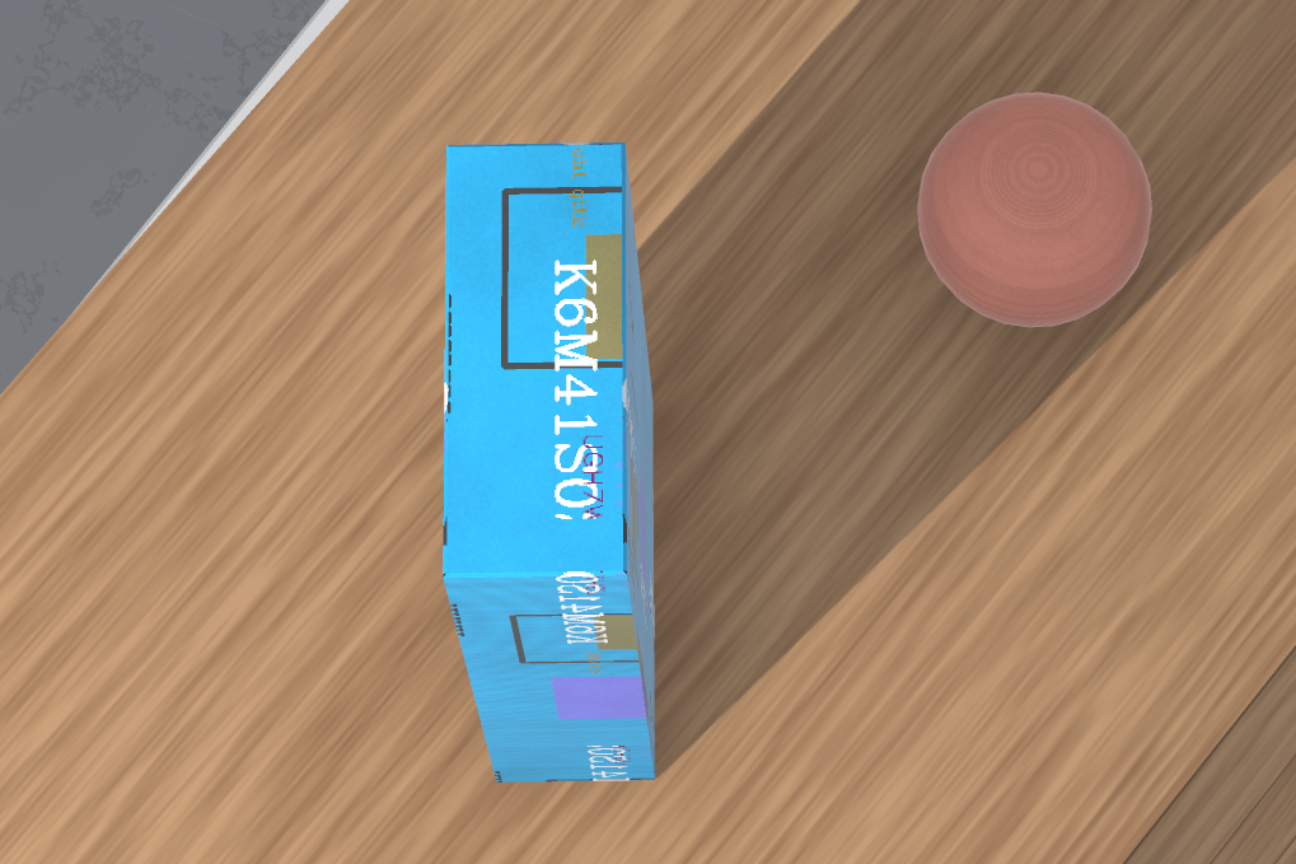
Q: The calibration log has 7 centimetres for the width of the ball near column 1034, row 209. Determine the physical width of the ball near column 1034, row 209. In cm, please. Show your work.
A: True size ≈ 7.0 cm (given)
No estimate is needed, so the answer is 7.0 cm.
